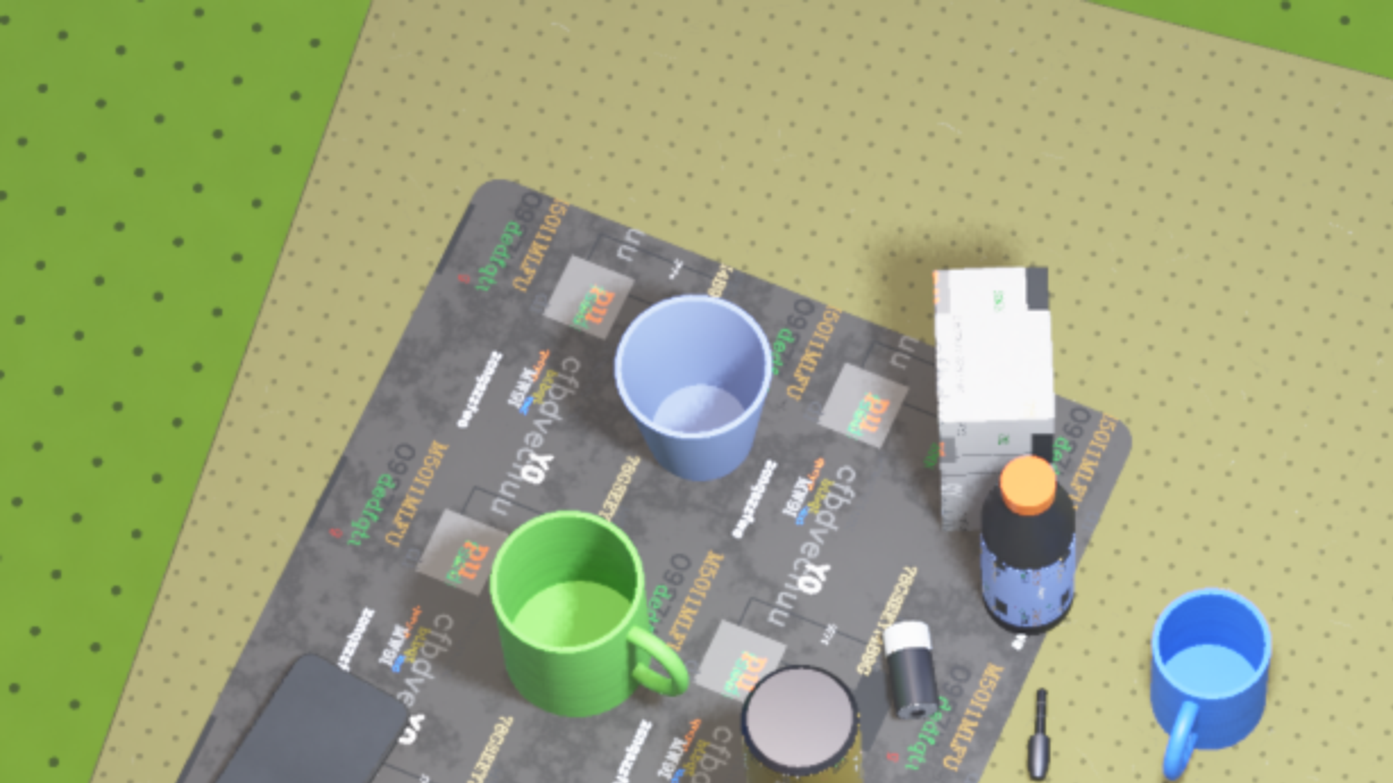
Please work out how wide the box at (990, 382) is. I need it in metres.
Approximately 0.06 meters
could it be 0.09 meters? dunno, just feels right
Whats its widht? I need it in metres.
Approximately 0.06 meters
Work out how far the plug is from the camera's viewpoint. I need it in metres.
Approximately 3.9 meters
